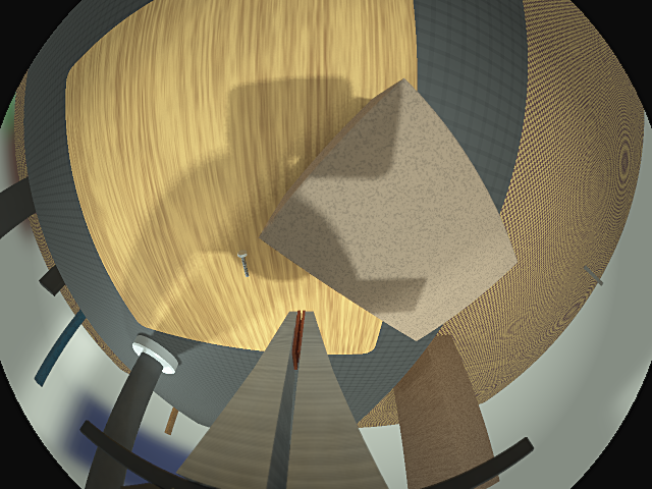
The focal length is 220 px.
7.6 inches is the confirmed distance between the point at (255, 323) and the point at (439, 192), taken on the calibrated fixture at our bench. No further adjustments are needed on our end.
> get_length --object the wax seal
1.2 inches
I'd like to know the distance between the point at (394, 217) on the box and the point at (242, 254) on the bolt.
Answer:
4.4 inches
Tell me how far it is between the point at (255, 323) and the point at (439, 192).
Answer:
7.6 inches
